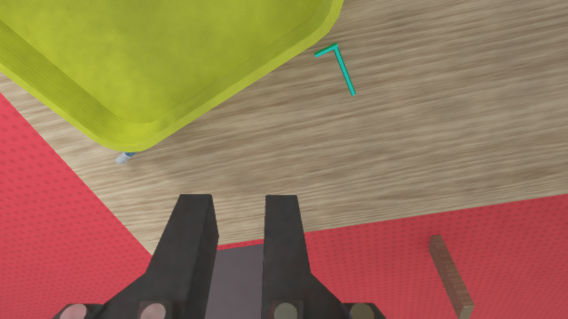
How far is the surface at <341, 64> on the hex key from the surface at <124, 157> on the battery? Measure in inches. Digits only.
10.7
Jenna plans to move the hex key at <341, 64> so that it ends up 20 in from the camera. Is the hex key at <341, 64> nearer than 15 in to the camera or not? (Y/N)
Y
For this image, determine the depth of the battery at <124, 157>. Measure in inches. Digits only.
14.4
